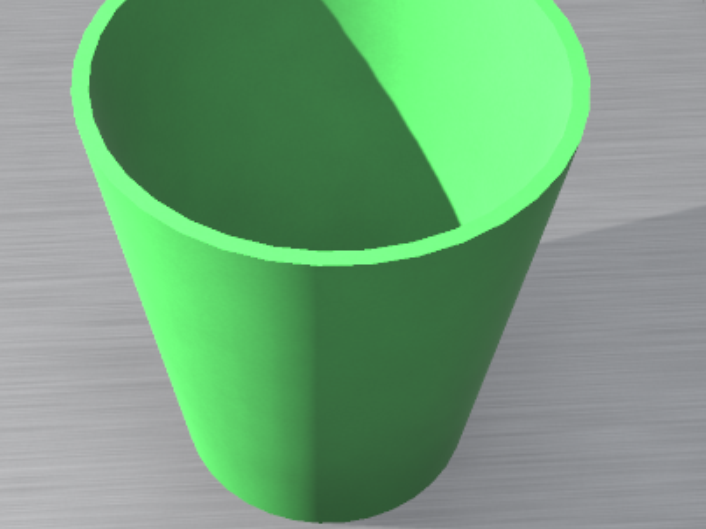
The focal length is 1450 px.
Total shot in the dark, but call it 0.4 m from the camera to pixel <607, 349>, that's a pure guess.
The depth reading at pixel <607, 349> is 0.34 m.
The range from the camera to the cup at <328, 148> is 0.315 m.
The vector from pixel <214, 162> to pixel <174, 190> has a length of 0.013 m.
